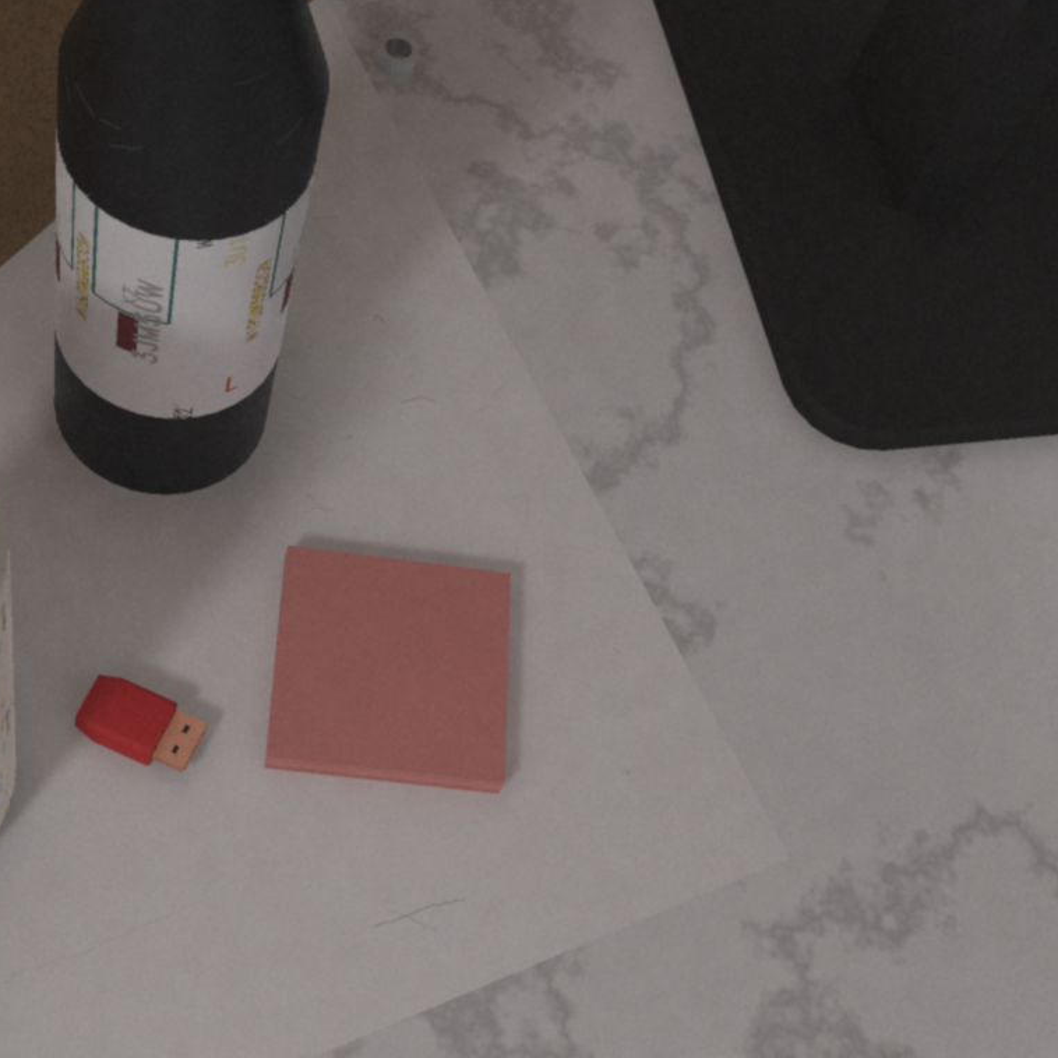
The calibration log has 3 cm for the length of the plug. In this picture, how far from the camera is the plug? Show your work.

Physical span ≈ 3.0 cm (your figure)
Opposite edges: (84, 699), (195, 749)
Span in pixels = √((195 - 84)² + (749 - 699)²) = 122 px
Focal length ≈ 1900 px
Depth = focal length · physical span / span in pixels = 1900 · 3.0 / 122 = 46.7 cm
